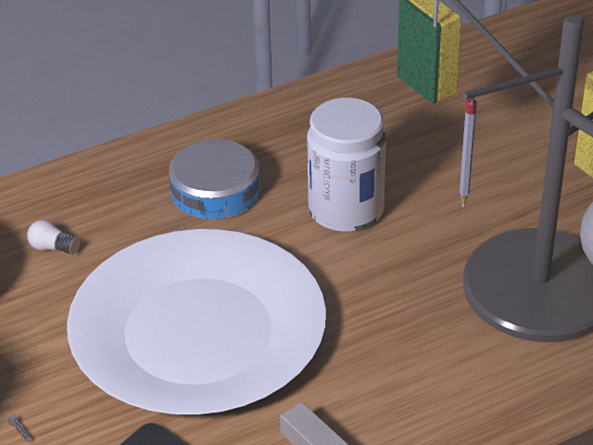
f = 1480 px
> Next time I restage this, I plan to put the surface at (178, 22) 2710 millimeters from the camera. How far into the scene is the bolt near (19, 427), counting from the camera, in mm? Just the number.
1191
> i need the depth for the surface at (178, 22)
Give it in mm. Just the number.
3051
